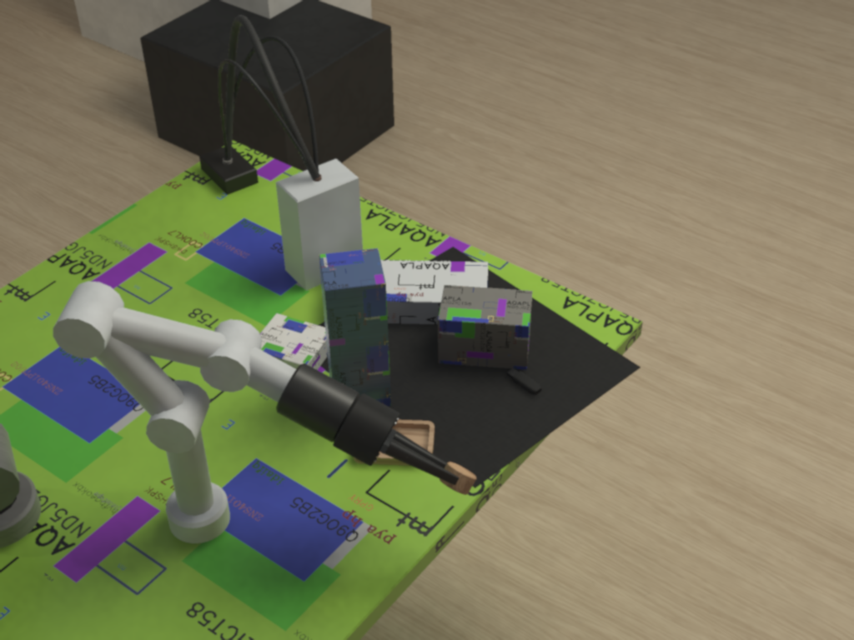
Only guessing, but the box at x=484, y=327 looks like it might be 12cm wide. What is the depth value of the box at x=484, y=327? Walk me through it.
Actual size ≈ 11.9 cm
Endpoints: (437, 323), (530, 330)
Size in pixels = √((530 − 437)² + (330 − 323)²) = 93 px
Focal length ≈ 1230 px
Distance = focal length × actual size / size in pixels = 1230 × 11.9 / 93 = 157.4 cm
